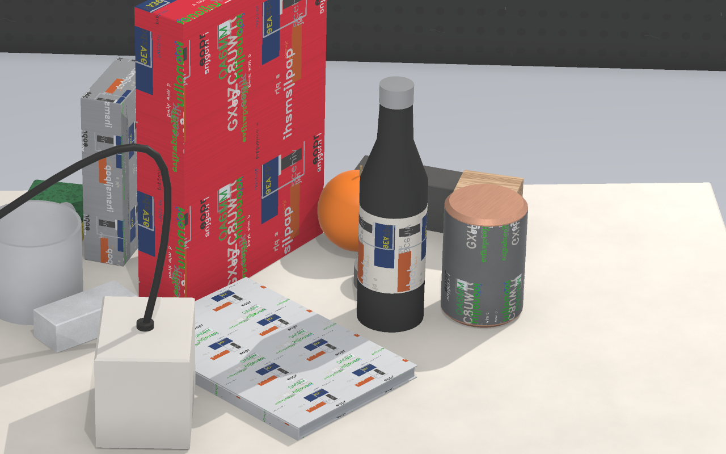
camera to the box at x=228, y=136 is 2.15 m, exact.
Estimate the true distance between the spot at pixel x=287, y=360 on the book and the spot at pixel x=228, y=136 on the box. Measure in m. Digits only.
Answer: 0.16
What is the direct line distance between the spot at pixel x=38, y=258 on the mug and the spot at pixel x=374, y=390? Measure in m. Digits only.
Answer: 0.25
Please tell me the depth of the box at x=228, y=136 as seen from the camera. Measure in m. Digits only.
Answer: 2.15
